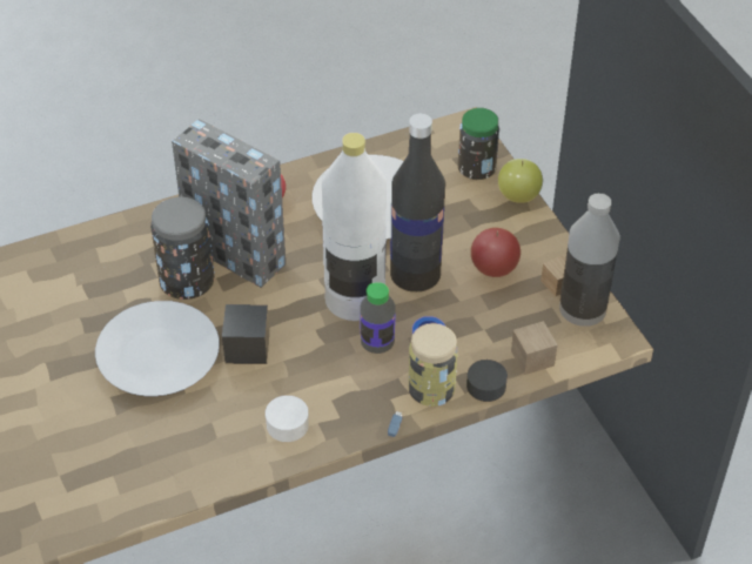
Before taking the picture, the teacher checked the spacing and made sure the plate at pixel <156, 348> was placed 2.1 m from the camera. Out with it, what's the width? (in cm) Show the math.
Distance from the camera = 210.0 cm (your figure)
Edges: (95, 355), (218, 341)
Size in the image = sqrt((218 - 95)**2 + (355 - 341)**2) = 124 px
Focal length ~ 1510 px
True size = distance from the camera * size in the image / focal length = 210.0 * 124 / 1510 = 17.2 cm
